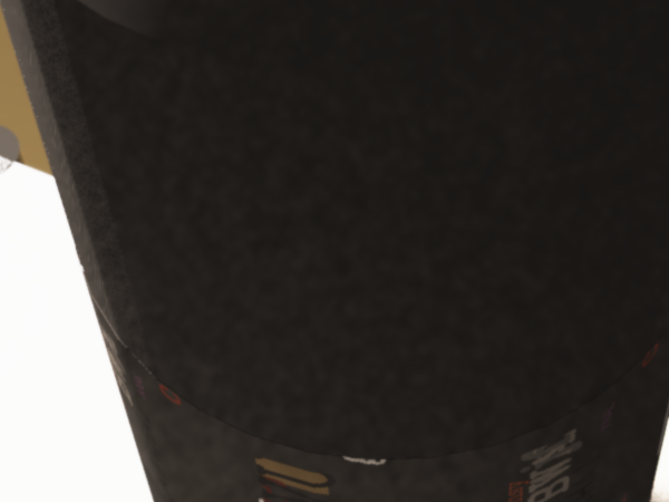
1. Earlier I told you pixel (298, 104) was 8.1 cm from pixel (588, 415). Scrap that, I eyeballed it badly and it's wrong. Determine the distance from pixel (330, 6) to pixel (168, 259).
~5.1 cm
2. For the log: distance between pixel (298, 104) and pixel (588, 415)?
Somewhere around 8.4 cm.
